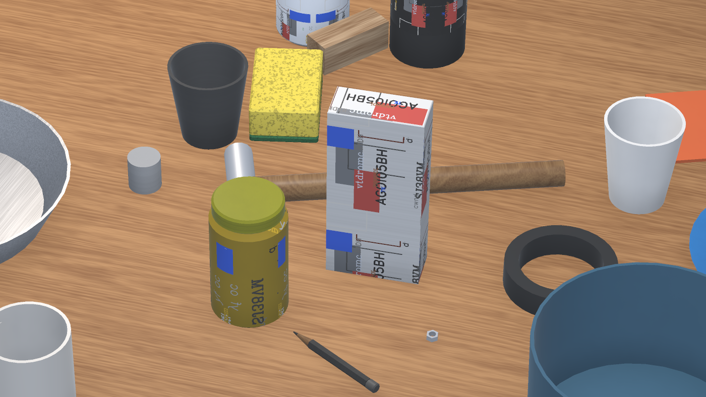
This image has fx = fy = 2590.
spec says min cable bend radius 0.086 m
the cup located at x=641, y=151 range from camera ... 2.34 m
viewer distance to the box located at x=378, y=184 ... 2.26 m
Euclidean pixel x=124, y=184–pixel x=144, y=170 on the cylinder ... 0.04 m
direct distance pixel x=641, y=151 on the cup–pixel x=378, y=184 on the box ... 0.25 m
